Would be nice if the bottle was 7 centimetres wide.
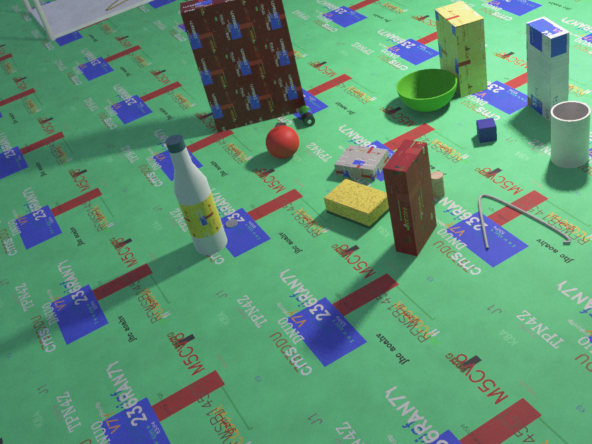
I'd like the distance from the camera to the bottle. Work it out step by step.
Real size ≈ 5.8 cm
Edge pixels: (177, 200), (209, 188)
Apparent size = √((209 − 177)² + (200 − 188)²) = 34 px
Focal length ≈ 750 px
Distance = focal length × real size ÷ apparent size = 750 × 5.8 ÷ 34 = 127.9 cm
